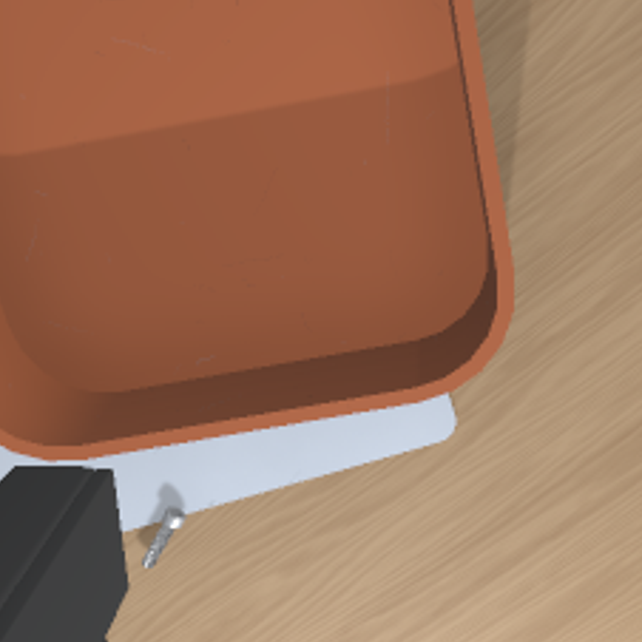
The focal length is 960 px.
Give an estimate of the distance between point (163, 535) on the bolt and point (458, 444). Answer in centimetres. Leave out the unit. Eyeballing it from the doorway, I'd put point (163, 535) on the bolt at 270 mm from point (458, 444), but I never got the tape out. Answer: 13.7
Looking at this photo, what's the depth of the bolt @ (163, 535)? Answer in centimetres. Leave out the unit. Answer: 43.4
